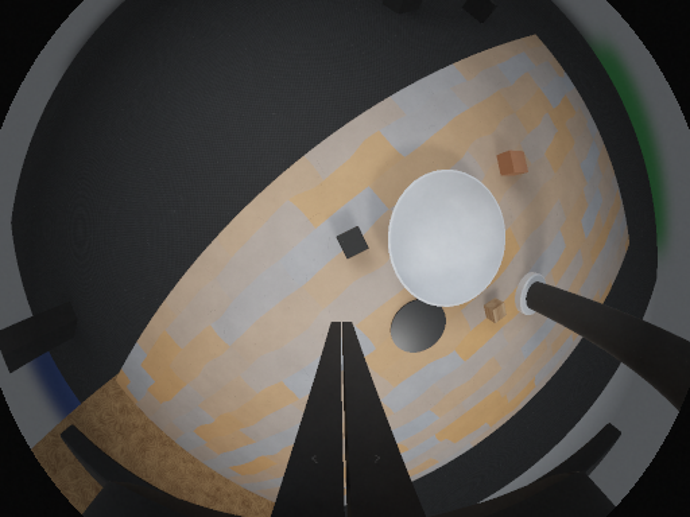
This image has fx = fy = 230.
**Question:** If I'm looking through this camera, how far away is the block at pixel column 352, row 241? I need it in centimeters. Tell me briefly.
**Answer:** 31 centimeters.

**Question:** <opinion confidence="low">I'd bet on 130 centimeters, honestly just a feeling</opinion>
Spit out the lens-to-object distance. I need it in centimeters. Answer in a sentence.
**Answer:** The depth is 31 centimeters.

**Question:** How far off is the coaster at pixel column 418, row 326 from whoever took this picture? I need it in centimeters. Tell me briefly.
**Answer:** 36.4 centimeters from the camera.

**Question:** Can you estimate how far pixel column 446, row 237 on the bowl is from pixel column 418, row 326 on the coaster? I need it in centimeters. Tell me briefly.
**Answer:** Looks like 15.6 centimeters.

